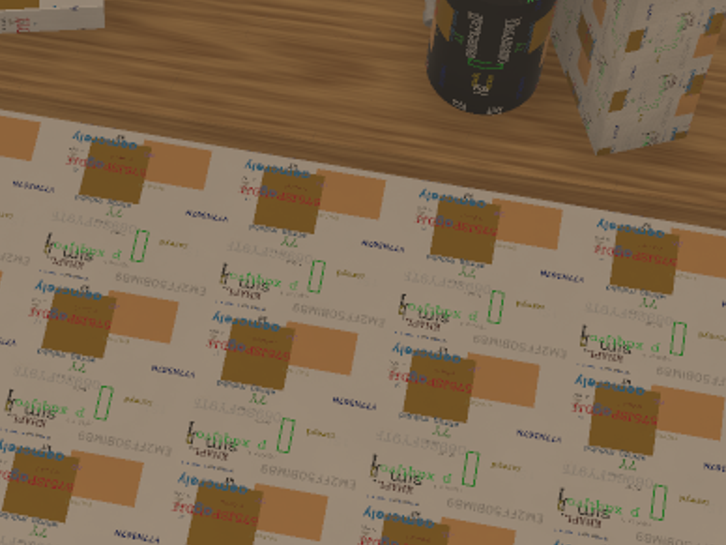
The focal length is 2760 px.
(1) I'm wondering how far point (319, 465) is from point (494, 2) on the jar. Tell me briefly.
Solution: Around 2.5 feet.
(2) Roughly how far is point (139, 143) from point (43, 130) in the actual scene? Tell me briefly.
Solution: I'd say 0.3 feet.
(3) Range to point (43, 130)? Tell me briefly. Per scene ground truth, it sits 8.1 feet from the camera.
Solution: The stated value is 8.1 feet.
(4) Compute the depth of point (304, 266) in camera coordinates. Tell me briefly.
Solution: The camera is 7.9 feet from point (304, 266).
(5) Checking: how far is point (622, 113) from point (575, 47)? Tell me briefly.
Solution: I get 0.2 feet.
